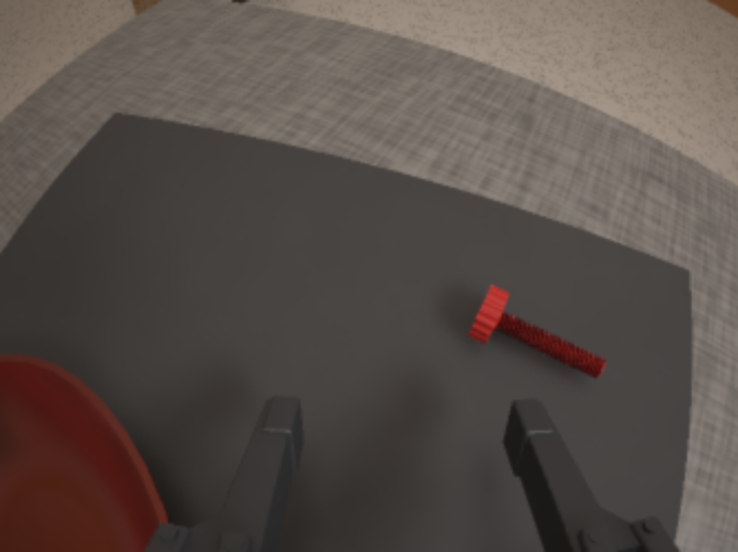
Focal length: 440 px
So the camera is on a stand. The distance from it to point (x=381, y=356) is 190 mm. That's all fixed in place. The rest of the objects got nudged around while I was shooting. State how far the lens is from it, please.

190 mm.

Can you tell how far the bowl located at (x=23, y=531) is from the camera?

137 mm.

